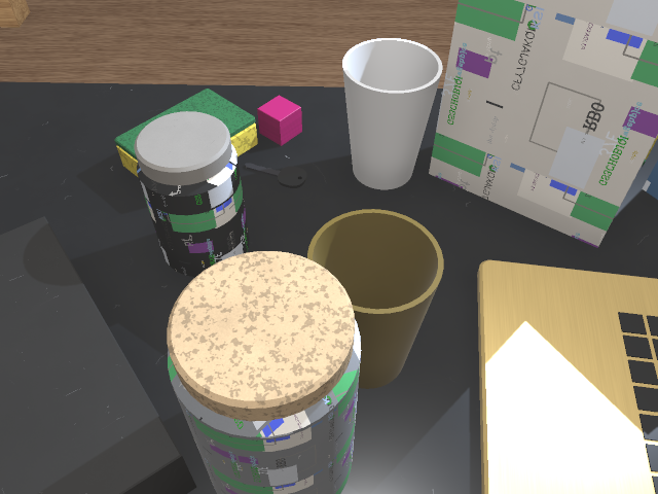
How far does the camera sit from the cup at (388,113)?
I'd estimate 44 cm.
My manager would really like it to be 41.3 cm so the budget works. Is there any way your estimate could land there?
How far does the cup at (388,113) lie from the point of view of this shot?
Close to 44 cm.
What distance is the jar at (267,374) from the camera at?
Somewhere near 23 cm.
